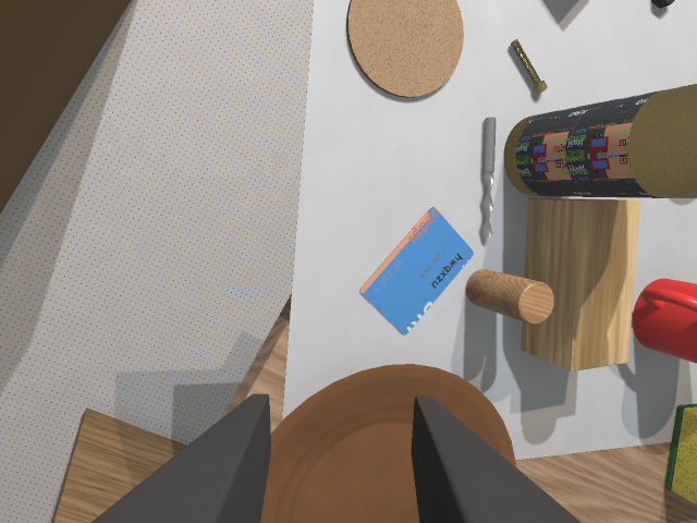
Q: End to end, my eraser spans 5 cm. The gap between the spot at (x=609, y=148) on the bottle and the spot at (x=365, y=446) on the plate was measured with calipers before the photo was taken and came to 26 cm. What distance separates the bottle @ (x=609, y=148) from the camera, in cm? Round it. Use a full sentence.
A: Measured from the camera, the bottle @ (x=609, y=148) is 31 cm away.
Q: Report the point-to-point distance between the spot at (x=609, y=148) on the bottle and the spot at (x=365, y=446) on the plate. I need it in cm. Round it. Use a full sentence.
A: In the real scene, the spot at (x=609, y=148) on the bottle and the spot at (x=365, y=446) on the plate are separated by 26 cm, point to point.
